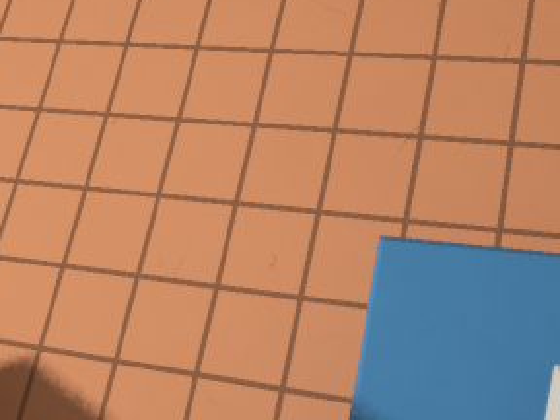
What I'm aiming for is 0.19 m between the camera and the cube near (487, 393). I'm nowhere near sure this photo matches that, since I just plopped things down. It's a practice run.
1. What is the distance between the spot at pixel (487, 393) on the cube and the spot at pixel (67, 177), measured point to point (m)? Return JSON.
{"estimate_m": 0.141}
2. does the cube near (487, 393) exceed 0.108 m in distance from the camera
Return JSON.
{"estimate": true}
